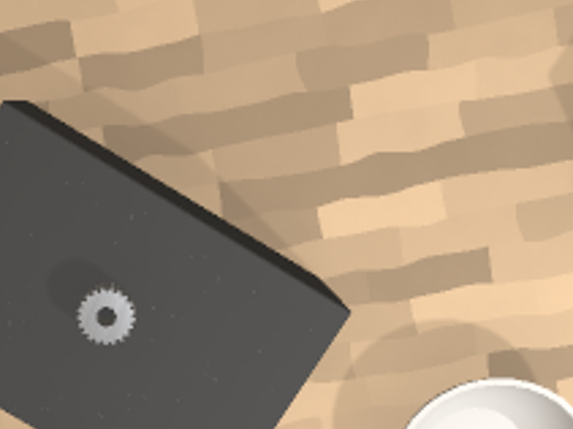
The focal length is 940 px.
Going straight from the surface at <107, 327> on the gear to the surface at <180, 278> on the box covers 0.036 m.
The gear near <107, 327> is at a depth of 0.362 m.
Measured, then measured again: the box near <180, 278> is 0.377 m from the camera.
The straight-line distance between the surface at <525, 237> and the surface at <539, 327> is 0.045 m.
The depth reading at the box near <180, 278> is 0.377 m.
